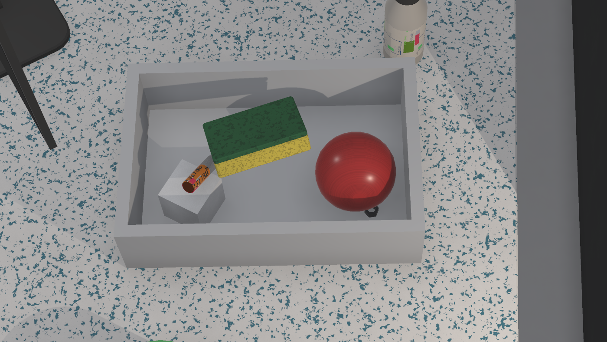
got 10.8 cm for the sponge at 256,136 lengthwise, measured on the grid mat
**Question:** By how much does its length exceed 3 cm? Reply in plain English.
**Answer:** That would be 7.8 cm.

